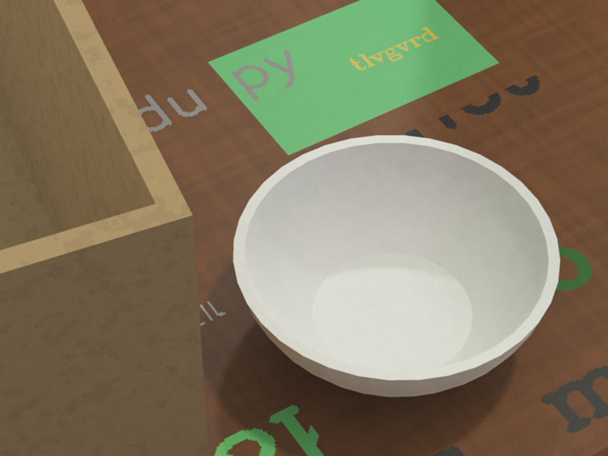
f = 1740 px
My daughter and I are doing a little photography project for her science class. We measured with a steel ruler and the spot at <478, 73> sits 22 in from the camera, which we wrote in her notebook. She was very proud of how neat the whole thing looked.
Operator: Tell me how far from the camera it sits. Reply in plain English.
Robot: Depth: 22 in.
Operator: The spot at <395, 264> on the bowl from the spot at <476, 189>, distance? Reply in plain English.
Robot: Straight line: 1.2 in.
